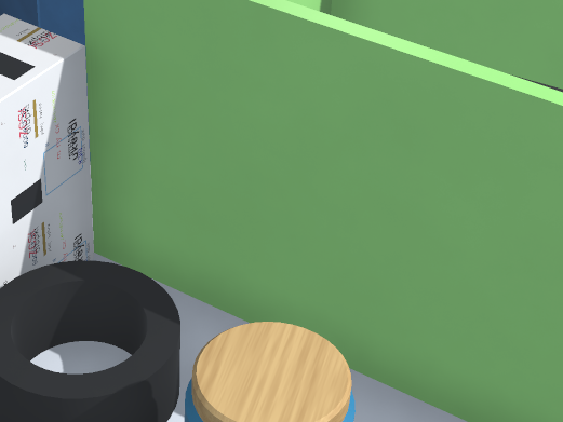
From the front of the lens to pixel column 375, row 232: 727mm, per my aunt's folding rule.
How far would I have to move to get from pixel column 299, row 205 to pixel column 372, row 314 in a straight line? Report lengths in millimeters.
76 mm.

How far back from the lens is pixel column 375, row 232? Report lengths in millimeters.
727 mm.

